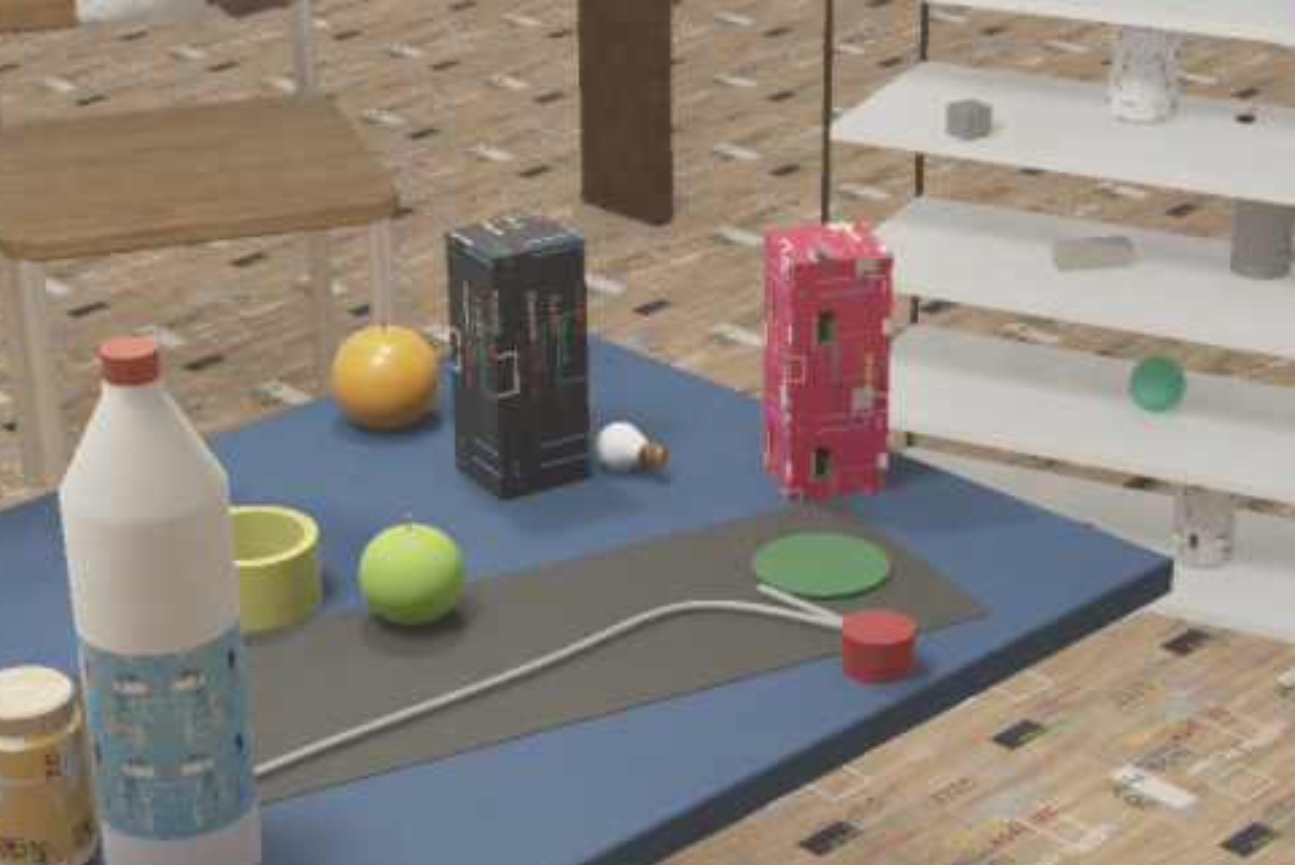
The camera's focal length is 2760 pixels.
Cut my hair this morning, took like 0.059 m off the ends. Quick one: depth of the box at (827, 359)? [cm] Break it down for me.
Real size ≈ 8.9 cm
Endpoints: (766, 359), (889, 362)
Size in the image = sqrt((889 - 766)^2 + (362 - 359)^2) = 123 px
Depth = focal length * real size / size in the image = 2760 * 8.9 / 123 = 199.7 cm
